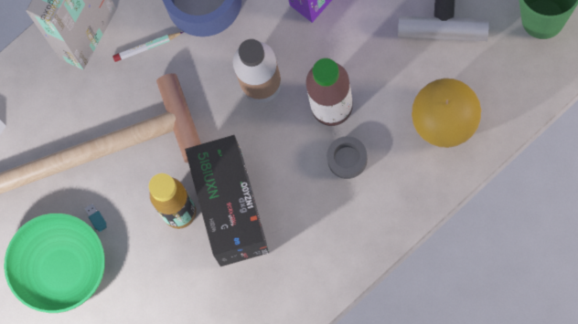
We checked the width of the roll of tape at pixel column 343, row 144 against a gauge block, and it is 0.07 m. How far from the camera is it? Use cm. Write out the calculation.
Actual span: about 7.0 cm (your figure)
Endpoints: (326, 157), (367, 157)
Span in pixels = 367 - 326 = 41 px
Focal length: about 1500 px
Depth = focal length * actual span / span in pixels = 1500 * 7.0 / 41 = 256.1 cm
